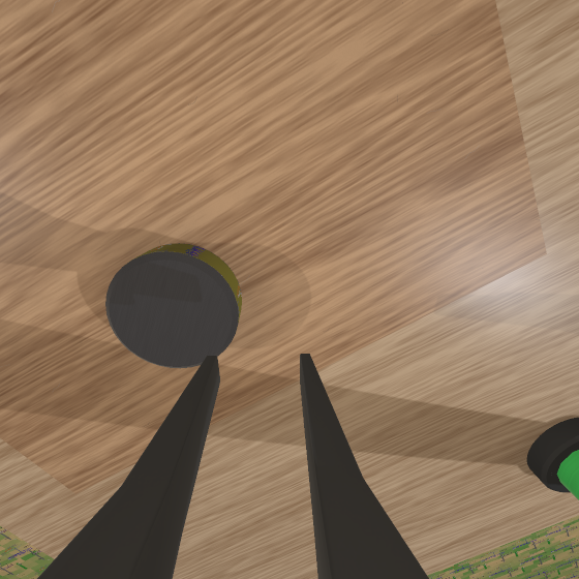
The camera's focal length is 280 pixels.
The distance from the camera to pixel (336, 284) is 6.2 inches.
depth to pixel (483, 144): 5.4 inches
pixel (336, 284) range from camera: 6.2 inches
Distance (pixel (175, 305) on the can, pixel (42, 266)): 3 inches
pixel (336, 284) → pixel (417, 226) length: 2.1 inches
